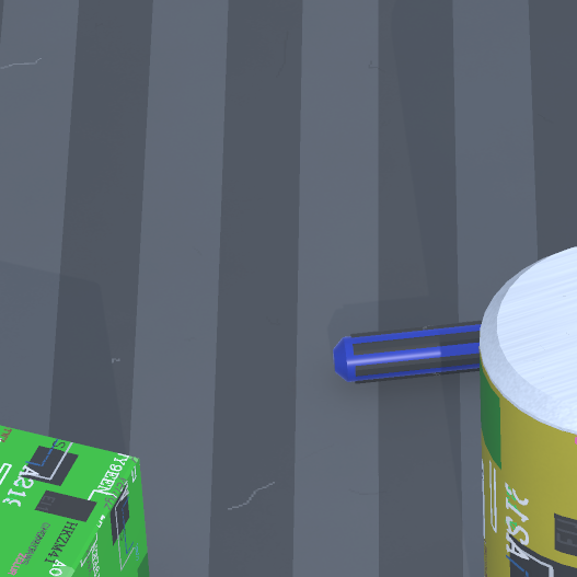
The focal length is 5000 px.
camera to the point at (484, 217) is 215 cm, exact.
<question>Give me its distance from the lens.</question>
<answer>215 cm</answer>
